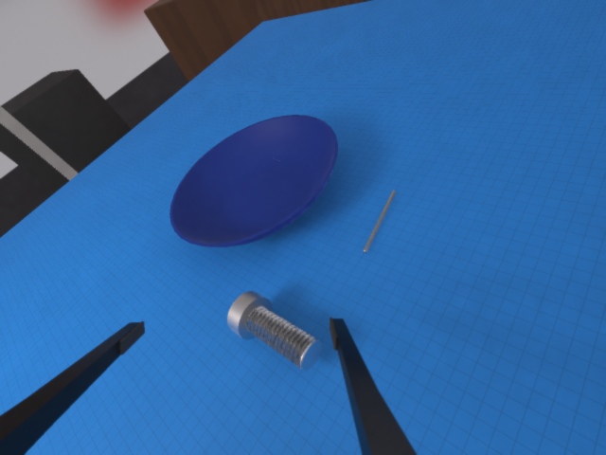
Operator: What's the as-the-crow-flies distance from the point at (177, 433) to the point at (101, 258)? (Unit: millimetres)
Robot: 245 mm
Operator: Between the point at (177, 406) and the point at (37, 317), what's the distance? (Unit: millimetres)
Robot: 238 mm
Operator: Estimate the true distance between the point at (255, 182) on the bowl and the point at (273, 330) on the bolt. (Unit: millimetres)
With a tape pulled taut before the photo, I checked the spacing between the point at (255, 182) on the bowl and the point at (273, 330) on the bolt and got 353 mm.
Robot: 353 mm
